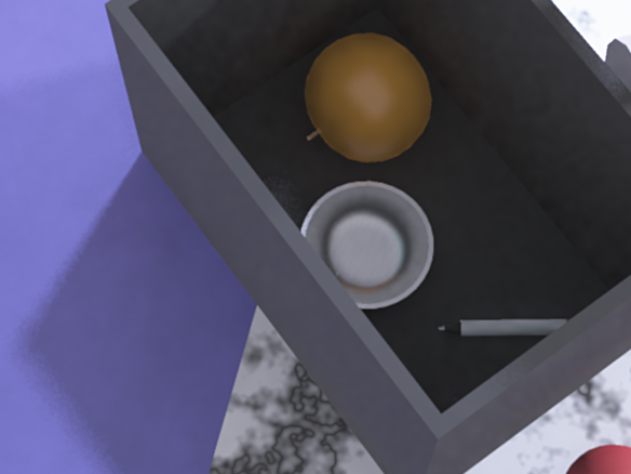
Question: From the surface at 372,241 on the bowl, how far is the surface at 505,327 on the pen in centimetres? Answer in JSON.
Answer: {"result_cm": 10.3}

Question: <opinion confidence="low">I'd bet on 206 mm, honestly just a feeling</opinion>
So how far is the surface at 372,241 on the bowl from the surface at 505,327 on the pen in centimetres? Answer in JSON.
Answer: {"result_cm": 10.3}

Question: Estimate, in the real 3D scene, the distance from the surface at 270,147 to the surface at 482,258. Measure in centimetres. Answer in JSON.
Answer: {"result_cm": 16}

